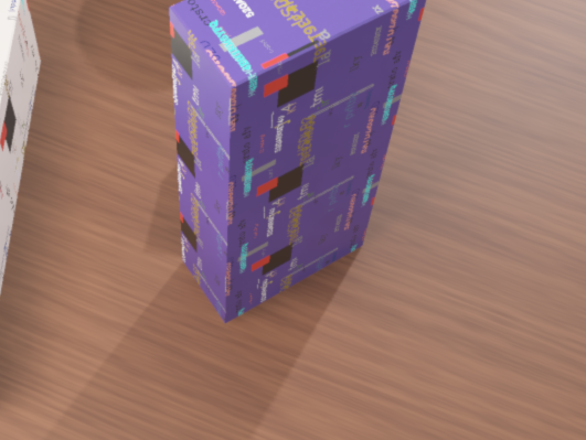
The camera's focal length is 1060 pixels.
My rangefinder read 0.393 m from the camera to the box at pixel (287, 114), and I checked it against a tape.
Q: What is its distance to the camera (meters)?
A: The depth is 0.393 m.
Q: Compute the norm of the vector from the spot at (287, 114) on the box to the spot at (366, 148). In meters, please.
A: It comes to 0.074 m.
